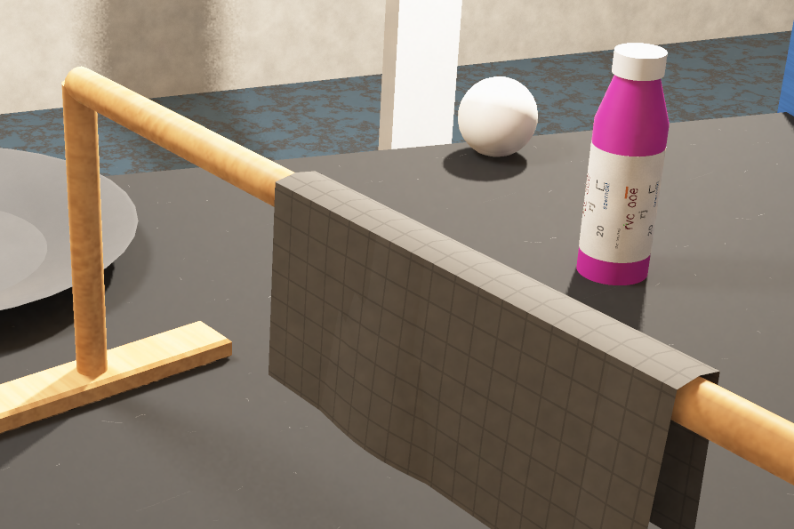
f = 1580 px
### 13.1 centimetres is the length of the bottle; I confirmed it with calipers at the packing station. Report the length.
13.1 centimetres

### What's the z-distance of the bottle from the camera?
84.2 centimetres

